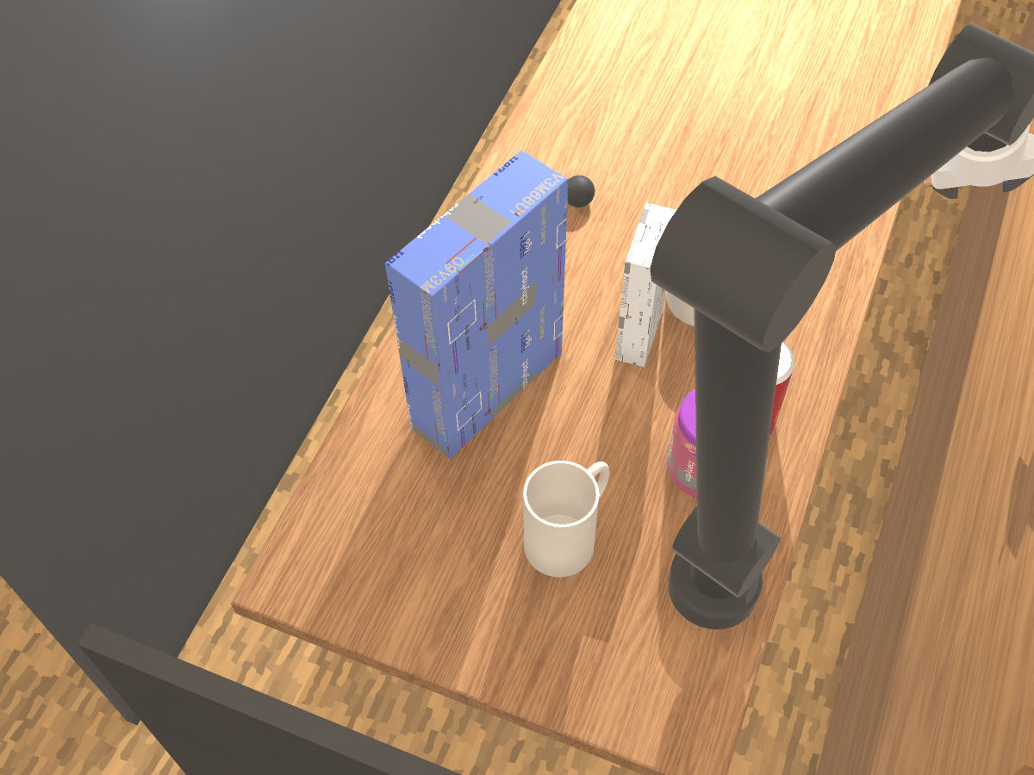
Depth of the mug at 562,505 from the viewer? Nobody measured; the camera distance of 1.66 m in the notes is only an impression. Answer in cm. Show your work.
Real size: about 6.9 cm
Edge pixels: (524, 517), (596, 519)
Size in the image = sqrt((596 - 524)^2 + (519 - 517)^2) = 72 px
Focal length: about 1200 px
Distance = focal length * real size / size in the image = 1200 * 6.9 / 72 = 115.0 cm
